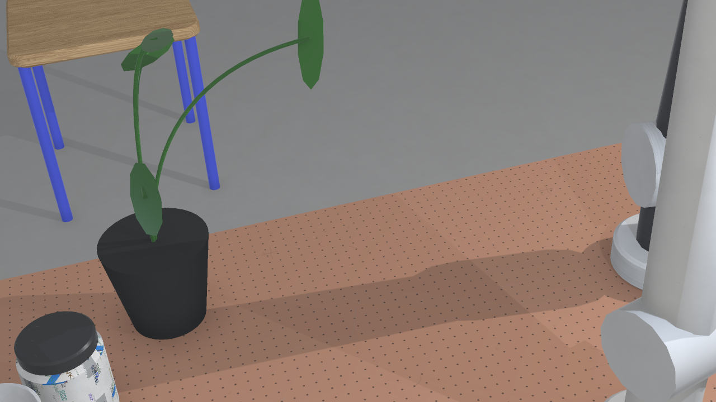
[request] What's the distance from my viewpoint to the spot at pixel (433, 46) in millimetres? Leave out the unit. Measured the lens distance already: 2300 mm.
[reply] 2300
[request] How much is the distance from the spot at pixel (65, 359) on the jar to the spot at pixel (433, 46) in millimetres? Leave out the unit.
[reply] 1821
